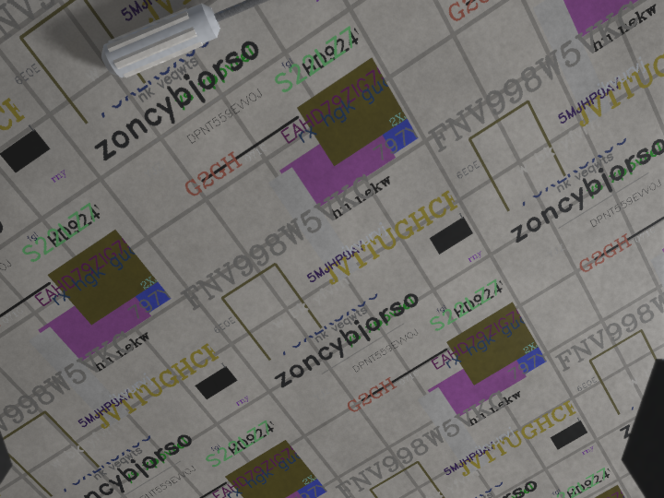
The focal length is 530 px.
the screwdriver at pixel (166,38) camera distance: 9 inches
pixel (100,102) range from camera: 9.8 inches
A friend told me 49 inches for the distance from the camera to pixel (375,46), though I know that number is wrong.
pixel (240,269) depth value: 10.9 inches
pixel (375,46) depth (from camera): 9.9 inches
